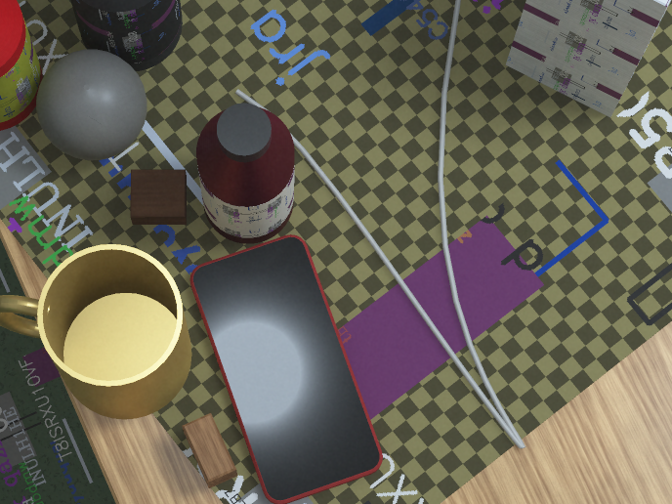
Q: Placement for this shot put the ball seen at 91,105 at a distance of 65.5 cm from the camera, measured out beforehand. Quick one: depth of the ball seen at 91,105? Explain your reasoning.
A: Depth = 65.5 cm (from the question)
No estimate is needed, so the answer is 65.5 cm.
